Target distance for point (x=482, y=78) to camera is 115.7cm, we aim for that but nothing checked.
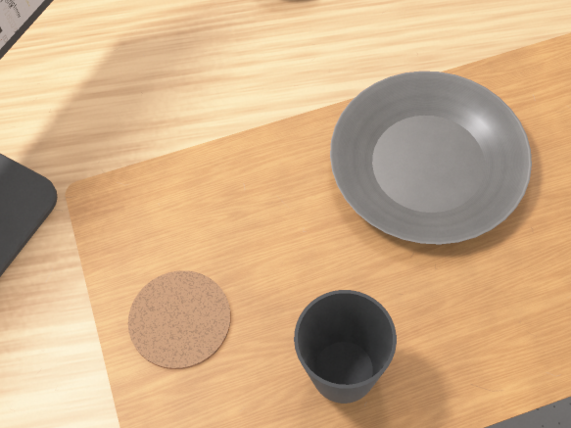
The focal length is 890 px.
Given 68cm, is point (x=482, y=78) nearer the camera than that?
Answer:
No.
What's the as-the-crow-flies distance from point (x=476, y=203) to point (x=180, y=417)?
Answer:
Straight-line distance, point (x=476, y=203) to point (x=180, y=417): 34.5cm.
